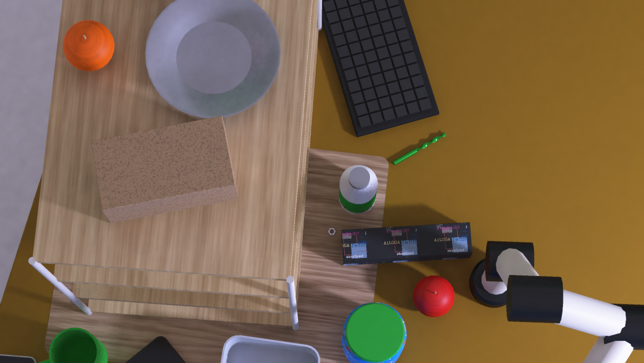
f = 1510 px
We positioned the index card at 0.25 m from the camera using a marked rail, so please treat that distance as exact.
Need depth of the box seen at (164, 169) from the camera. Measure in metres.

Its depth is about 1.73 m.

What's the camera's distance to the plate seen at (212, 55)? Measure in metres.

It's roughly 1.83 m from the lens.

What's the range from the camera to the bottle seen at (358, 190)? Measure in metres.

2.15 m or so.

